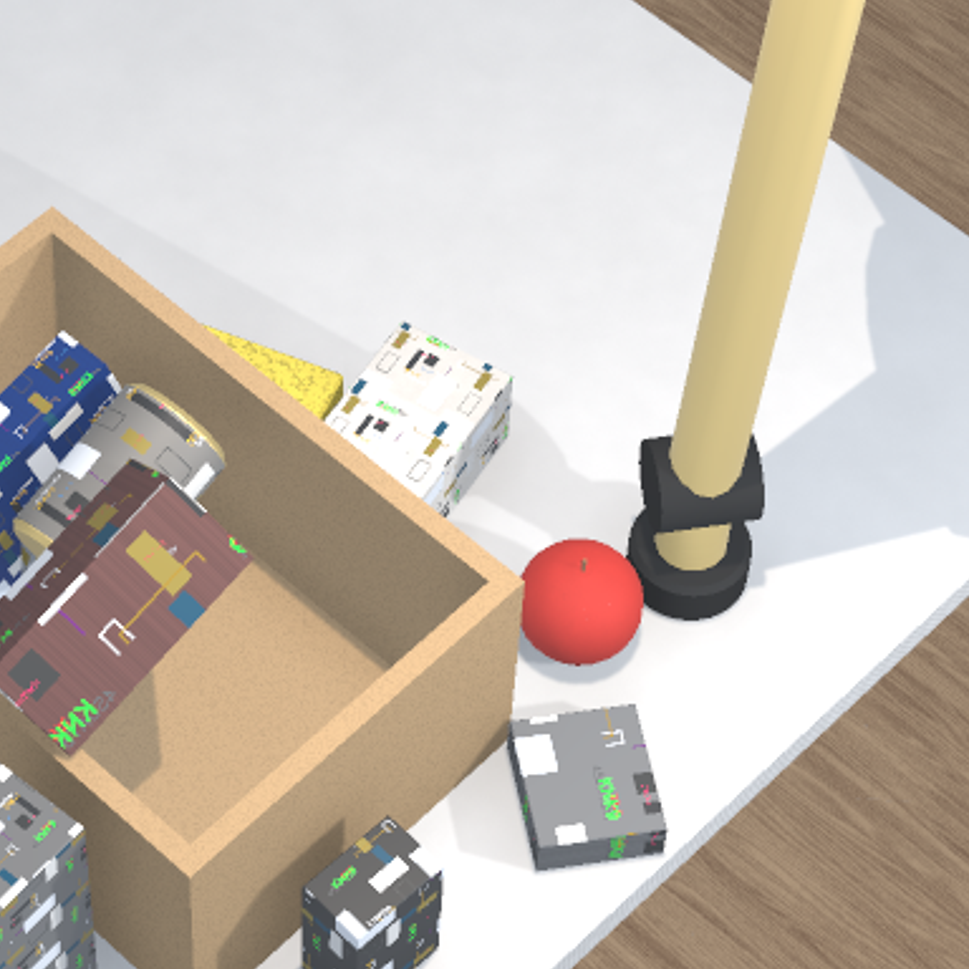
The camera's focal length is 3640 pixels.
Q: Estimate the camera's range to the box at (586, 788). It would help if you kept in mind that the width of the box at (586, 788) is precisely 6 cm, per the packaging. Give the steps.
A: Actual span = 6.0 cm (given)
Edge pixels: (520, 796), (652, 777)
Span in the image = sqrt((652 - 520)^2 + (796 - 777)^2) = 133 px
Distance from the camera = focal length * actual span / span in the image = 3640 * 6.0 / 133 = 164.2 cm
